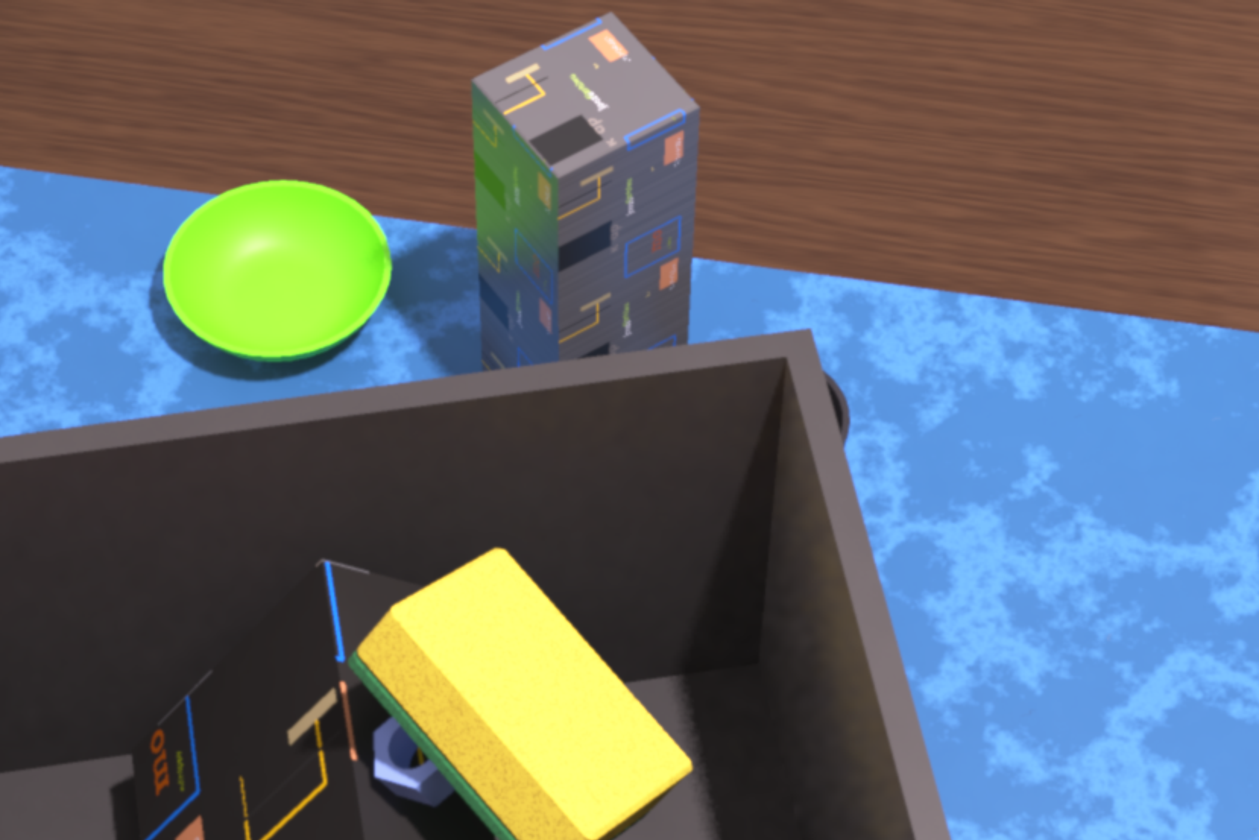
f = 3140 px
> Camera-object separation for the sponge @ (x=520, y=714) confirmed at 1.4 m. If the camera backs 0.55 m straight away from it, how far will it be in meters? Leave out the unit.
1.95
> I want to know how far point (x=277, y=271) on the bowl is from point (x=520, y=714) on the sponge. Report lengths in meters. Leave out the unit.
0.552
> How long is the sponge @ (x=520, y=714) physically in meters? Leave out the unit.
0.141
